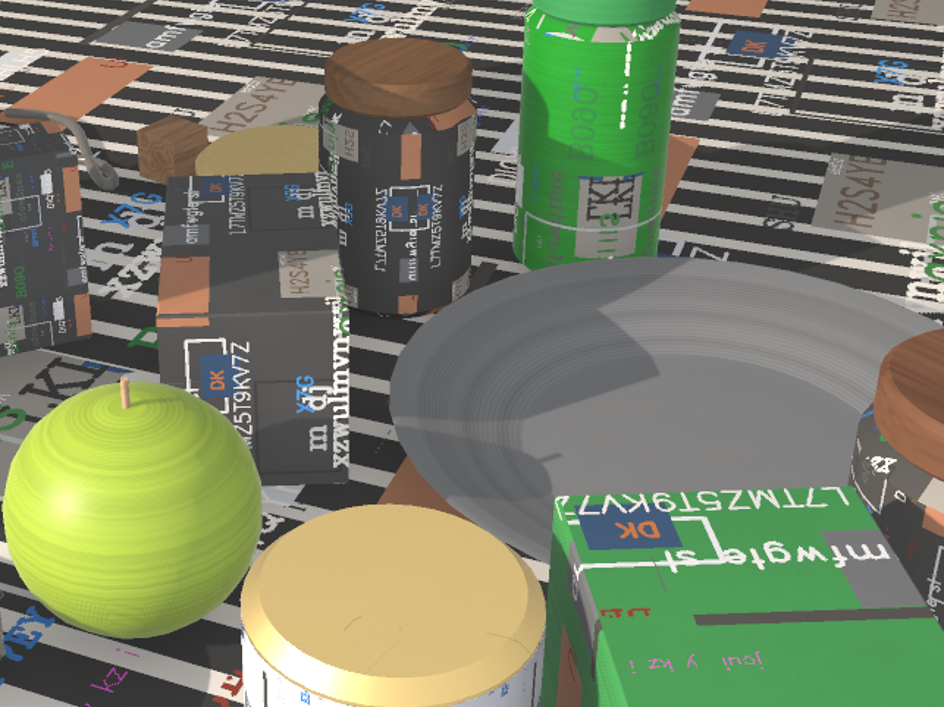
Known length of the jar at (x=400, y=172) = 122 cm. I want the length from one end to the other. 122 cm can't be right. It looks like about 122 mm.
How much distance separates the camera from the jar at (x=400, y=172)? about 646 mm
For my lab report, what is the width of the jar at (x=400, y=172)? about 62 mm
